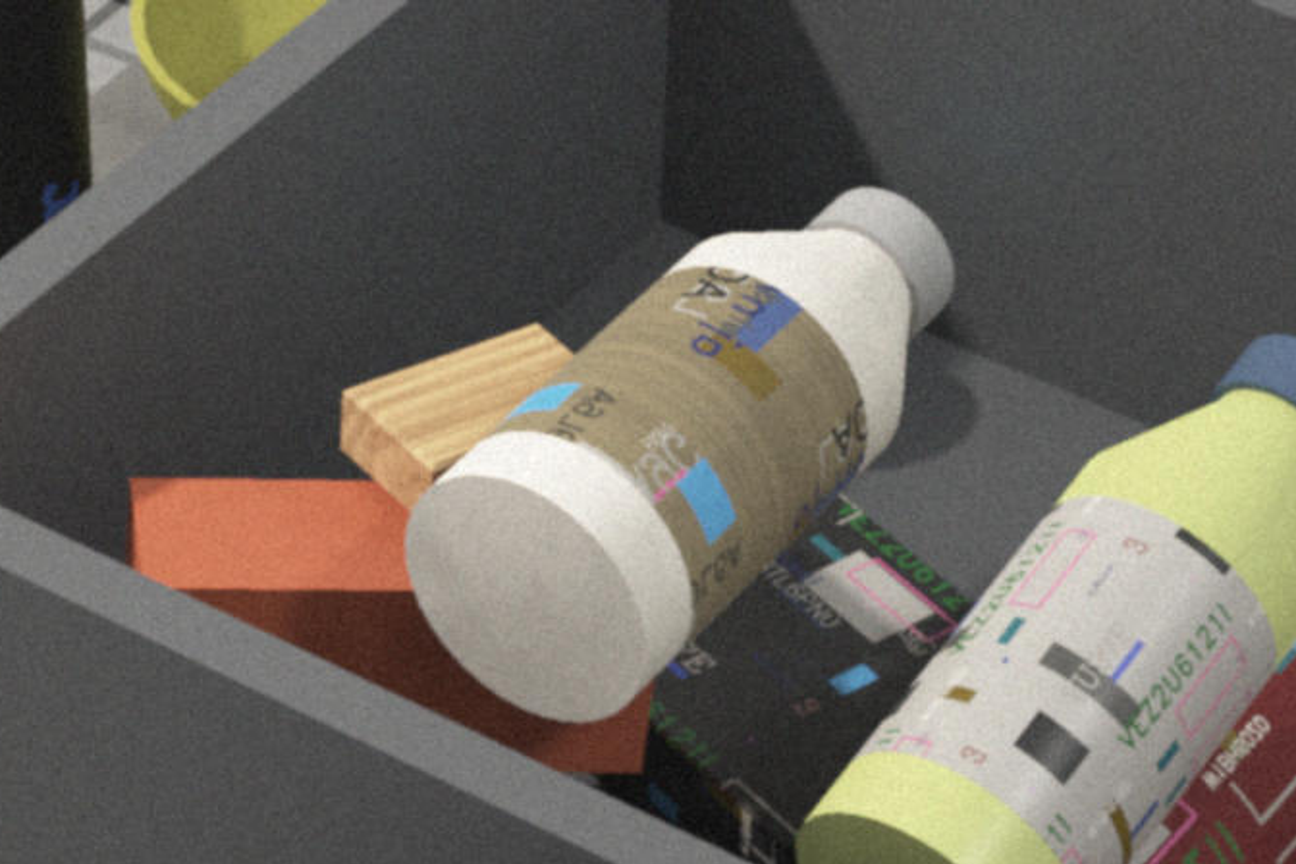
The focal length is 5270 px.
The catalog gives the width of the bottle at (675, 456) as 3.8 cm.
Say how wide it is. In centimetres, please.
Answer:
3.8
